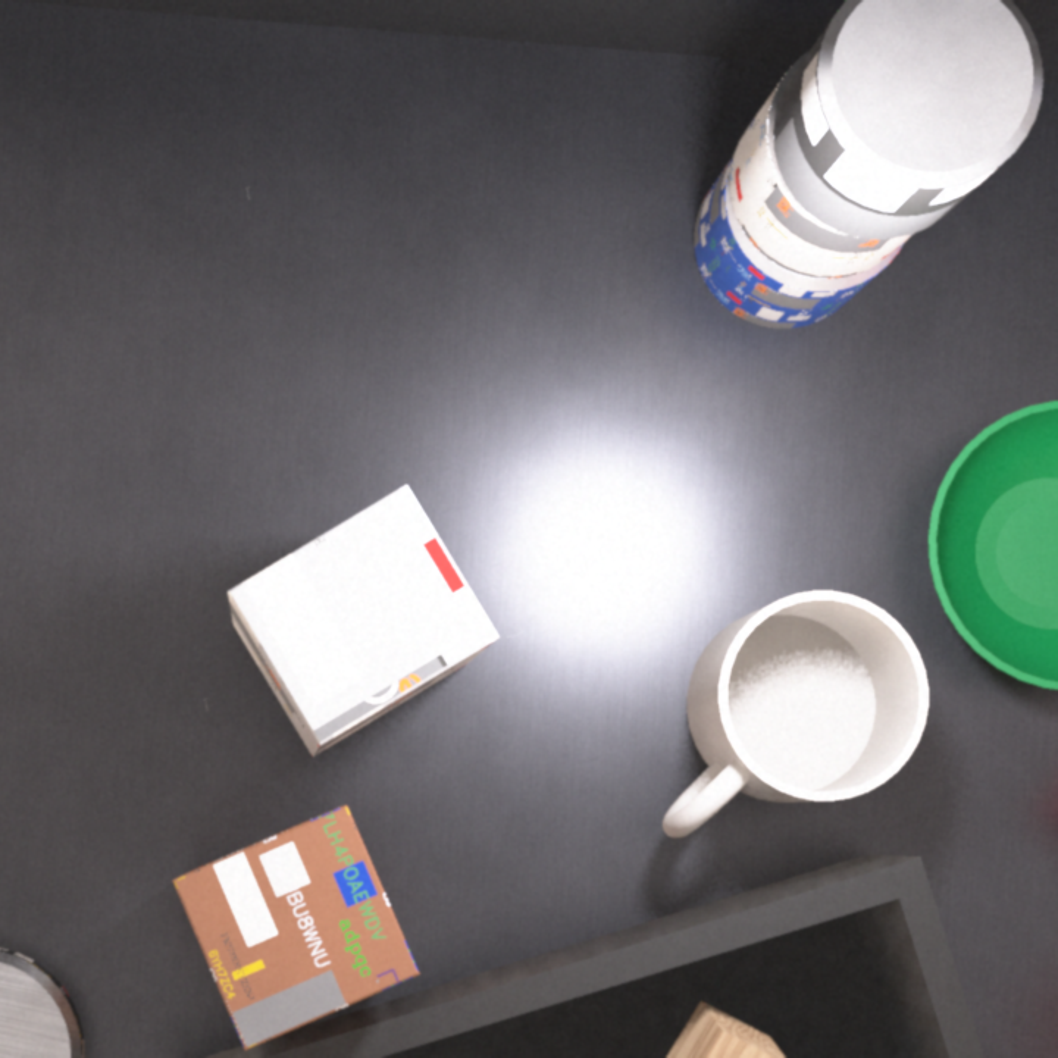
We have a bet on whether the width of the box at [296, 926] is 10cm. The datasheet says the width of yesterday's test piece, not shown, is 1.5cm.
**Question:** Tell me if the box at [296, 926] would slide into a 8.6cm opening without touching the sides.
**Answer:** Yes.

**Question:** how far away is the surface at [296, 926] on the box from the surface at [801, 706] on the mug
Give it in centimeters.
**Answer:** 29.9cm.

